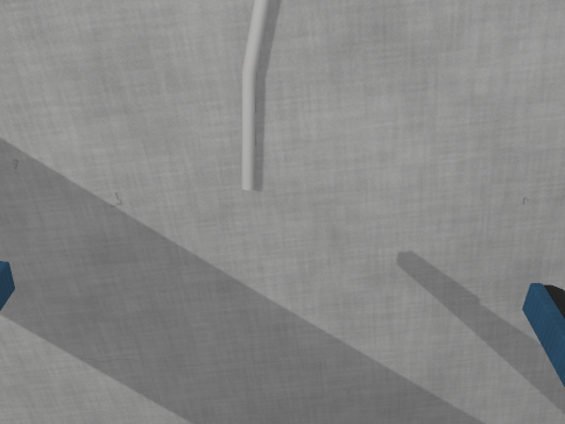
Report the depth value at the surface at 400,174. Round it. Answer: around 0.21 meters
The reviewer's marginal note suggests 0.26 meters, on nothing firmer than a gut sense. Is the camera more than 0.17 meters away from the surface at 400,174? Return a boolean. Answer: true
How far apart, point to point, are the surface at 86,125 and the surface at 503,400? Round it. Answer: around 0.23 meters
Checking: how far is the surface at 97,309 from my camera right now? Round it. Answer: around 0.24 meters
